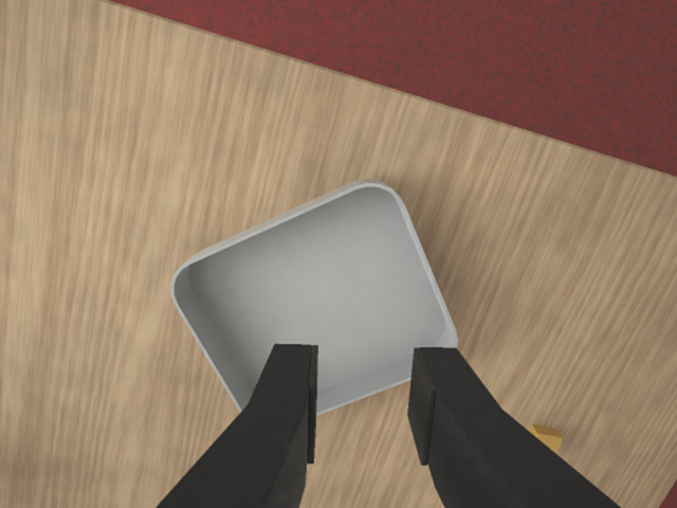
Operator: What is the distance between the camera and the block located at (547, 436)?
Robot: Its depth is about 330 mm.
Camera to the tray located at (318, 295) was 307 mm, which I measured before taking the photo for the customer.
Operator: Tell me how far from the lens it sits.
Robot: Depth: 307 mm.
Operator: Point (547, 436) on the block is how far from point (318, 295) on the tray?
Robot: 220 mm
